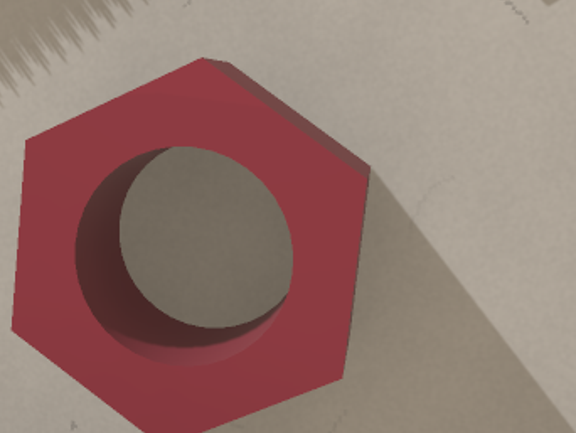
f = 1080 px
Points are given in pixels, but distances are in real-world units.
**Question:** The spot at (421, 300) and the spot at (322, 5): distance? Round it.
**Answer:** 4 cm

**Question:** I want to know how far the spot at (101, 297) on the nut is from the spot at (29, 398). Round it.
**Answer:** 3 cm

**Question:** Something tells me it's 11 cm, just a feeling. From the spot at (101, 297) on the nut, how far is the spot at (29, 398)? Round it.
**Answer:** 3 cm

